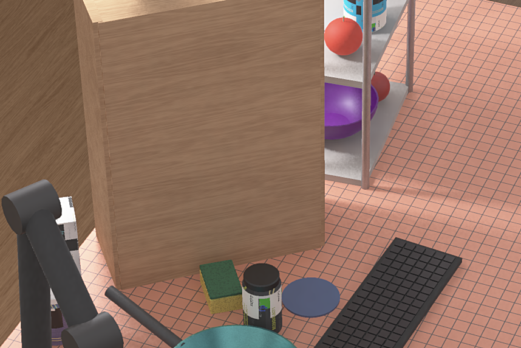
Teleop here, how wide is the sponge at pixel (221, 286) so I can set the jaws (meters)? Approximately 0.06 metres.
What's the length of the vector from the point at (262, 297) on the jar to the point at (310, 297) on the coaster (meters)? Approximately 0.16 metres.
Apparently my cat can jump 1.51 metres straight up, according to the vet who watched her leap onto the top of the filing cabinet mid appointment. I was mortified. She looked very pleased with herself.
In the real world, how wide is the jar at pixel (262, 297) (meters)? Approximately 0.07 metres.
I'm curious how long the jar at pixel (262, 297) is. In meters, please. Approximately 0.11 metres.
